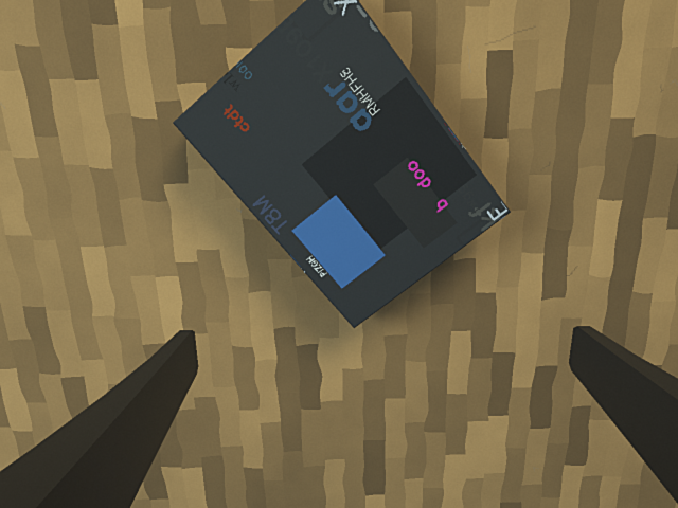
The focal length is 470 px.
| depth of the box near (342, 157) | 19 cm |
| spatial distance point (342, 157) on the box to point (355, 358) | 10.9 cm |
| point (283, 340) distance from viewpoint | 24.1 cm |
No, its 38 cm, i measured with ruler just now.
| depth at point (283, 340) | 38 cm |
